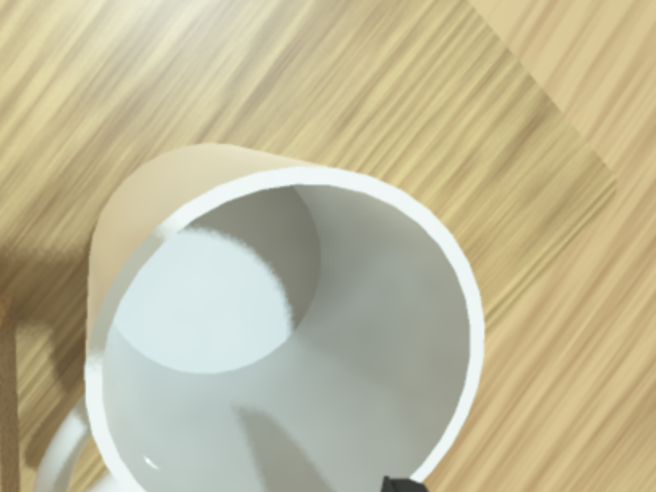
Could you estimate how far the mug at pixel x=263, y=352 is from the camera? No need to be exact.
Roughly 8 inches from the viewpoint.
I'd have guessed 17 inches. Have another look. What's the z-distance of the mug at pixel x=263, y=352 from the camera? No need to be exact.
Estimated at 8 inches.
